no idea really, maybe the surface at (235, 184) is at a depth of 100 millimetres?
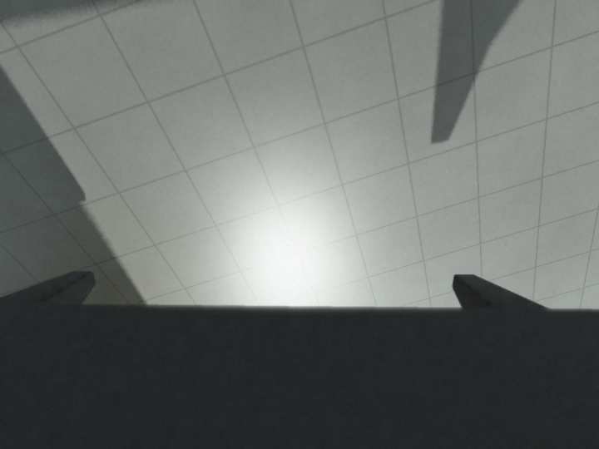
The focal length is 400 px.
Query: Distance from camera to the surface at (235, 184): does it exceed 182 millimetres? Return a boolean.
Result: false
